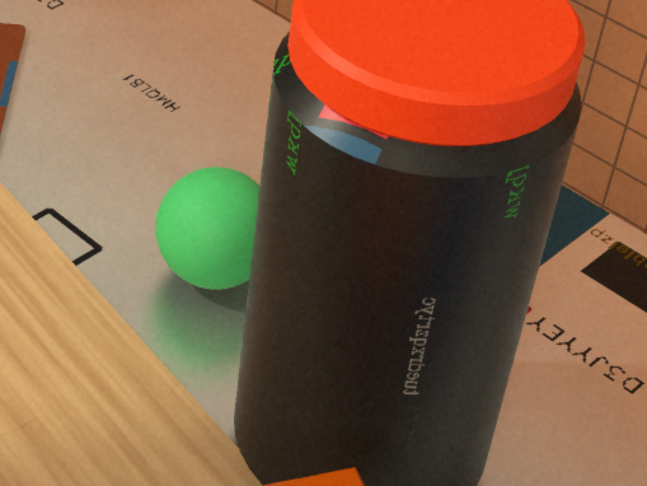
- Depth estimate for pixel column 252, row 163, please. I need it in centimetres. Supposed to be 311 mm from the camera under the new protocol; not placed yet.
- 56.3 cm
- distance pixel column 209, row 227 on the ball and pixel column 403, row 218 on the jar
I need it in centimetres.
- 13.5 cm
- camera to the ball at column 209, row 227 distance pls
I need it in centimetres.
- 48.4 cm
